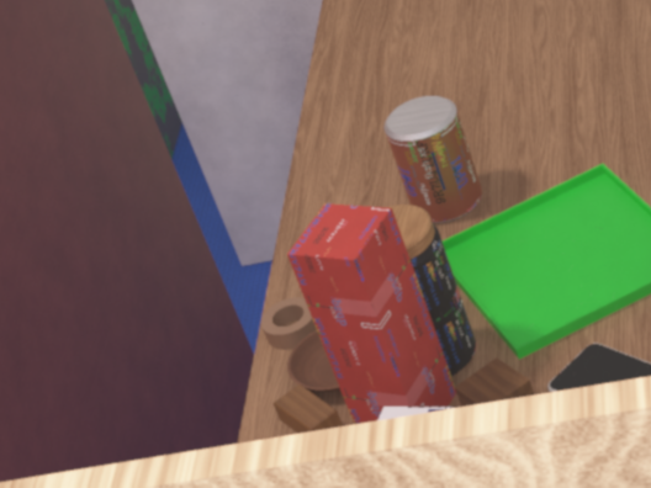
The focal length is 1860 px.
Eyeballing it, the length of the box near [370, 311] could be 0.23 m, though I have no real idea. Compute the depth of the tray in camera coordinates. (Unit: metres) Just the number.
1.75
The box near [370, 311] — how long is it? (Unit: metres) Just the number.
0.18
